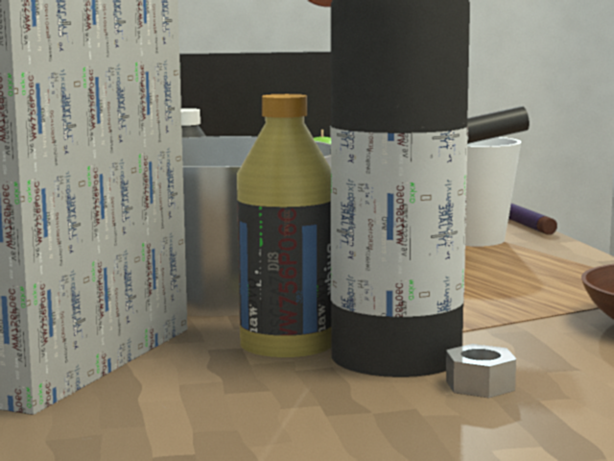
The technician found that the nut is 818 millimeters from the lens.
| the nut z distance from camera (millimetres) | 818 |
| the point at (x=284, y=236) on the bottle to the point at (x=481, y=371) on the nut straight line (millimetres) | 193 |
